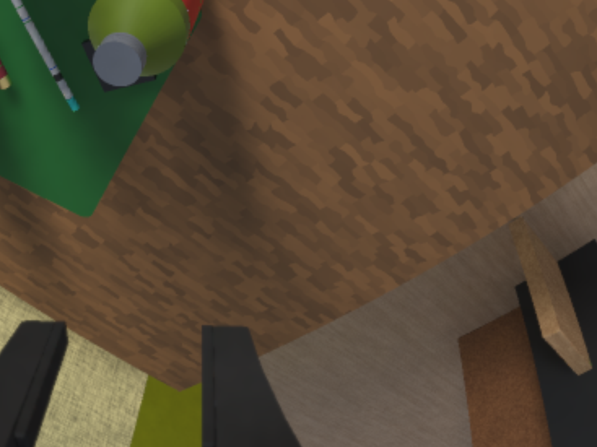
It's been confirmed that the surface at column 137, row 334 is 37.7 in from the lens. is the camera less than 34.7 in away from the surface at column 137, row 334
no

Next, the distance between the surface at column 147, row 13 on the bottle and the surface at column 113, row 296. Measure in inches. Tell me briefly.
I get 23.7 in.

